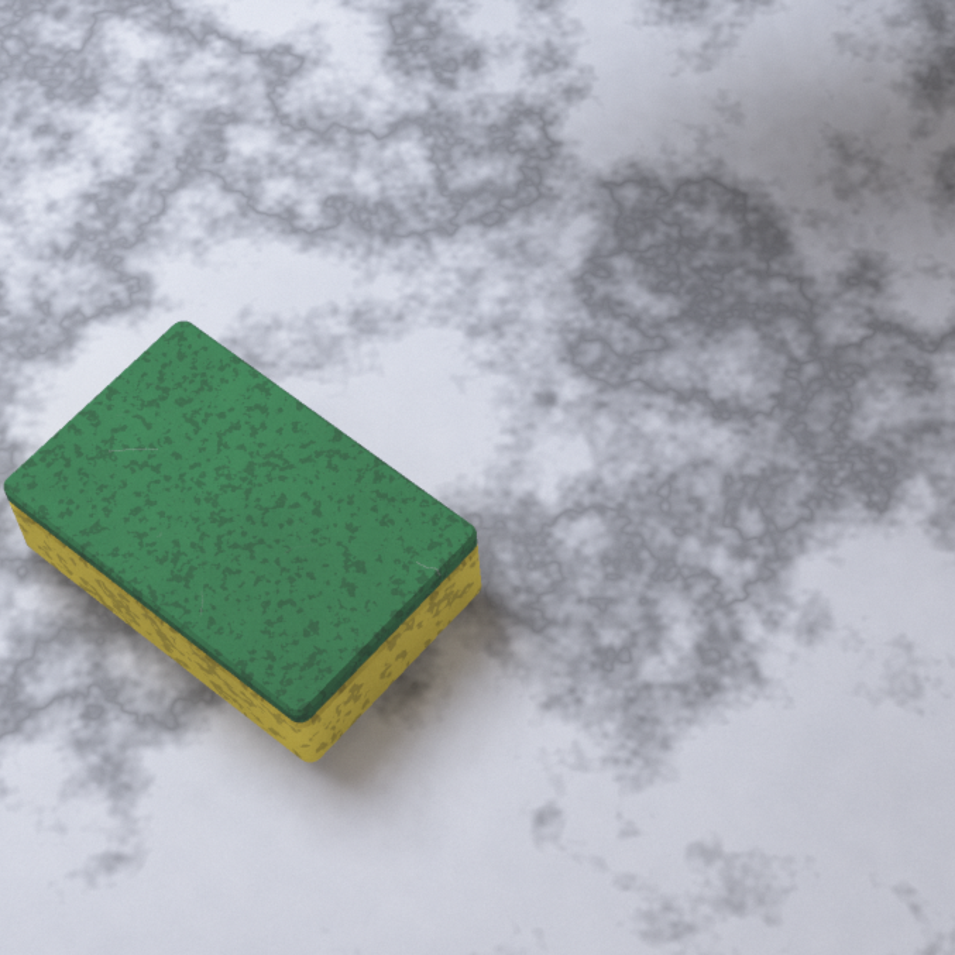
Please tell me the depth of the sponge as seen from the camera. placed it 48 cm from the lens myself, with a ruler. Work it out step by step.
Depth: about 48.0 cm (given)
Answer: 48.0 cm
